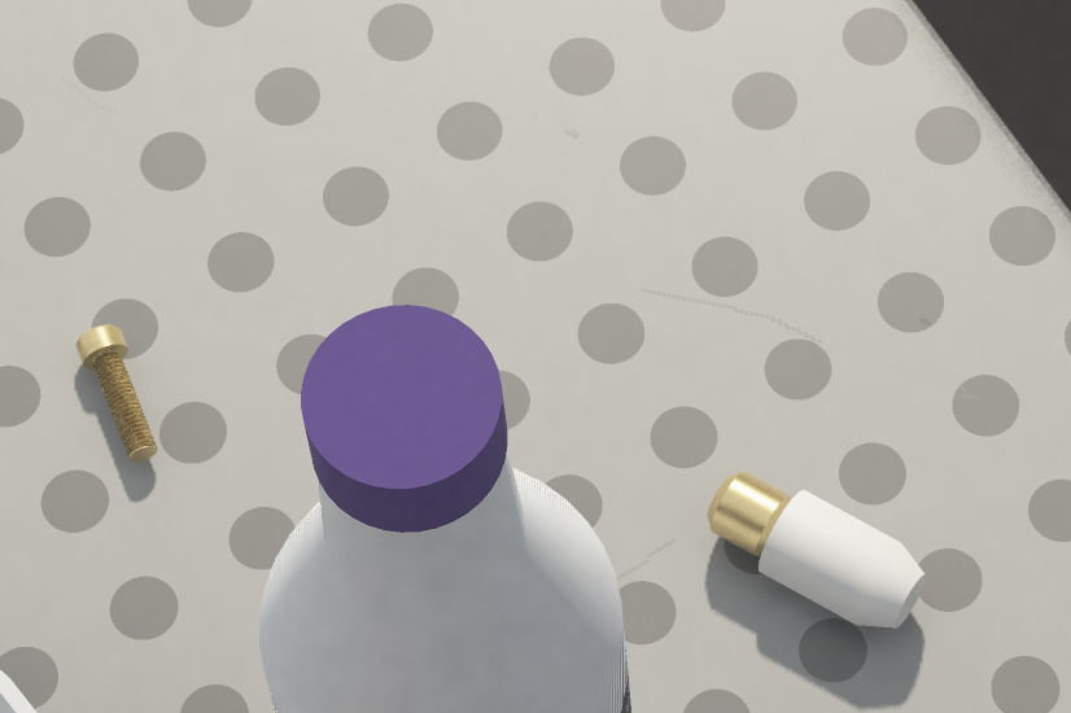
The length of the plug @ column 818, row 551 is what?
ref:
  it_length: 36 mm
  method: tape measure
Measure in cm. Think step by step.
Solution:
True size = 3.6 cm (from the question)
So the length is 3.6 cm.
